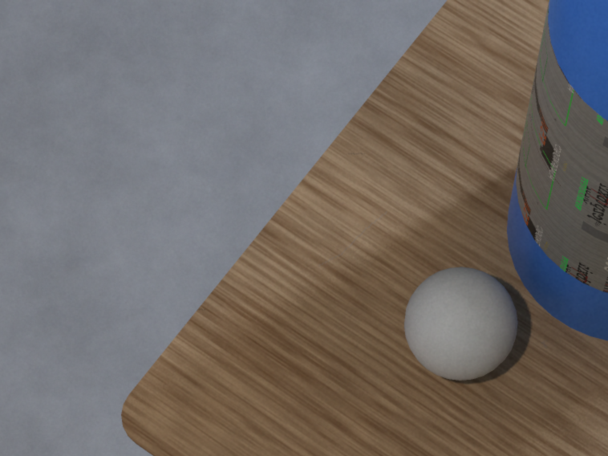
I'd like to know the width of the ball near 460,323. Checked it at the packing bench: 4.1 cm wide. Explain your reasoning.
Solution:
Actual size = 4.1 cm (given)
There's nothing to calculate: the width is 4.1 cm.
